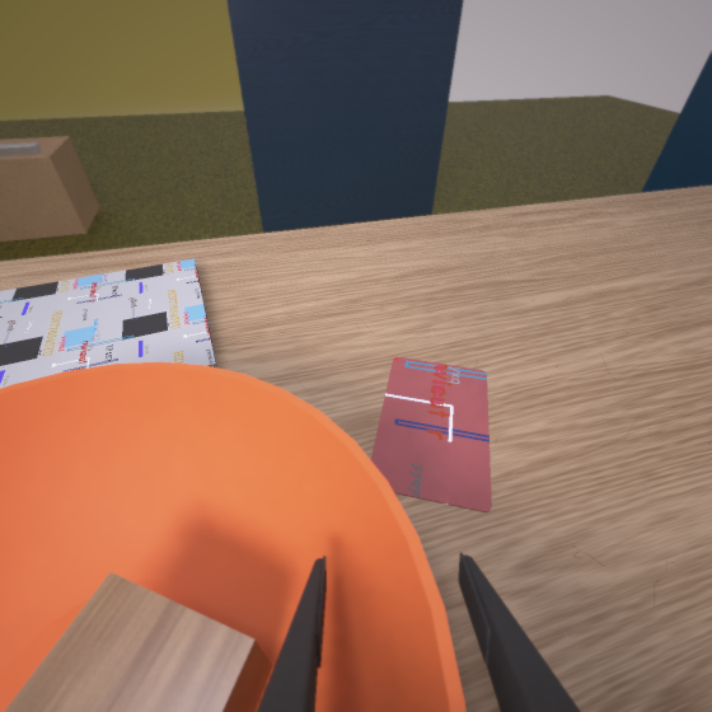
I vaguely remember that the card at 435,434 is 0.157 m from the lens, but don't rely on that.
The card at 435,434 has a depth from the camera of 0.19 m.
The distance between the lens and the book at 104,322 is 0.238 m.
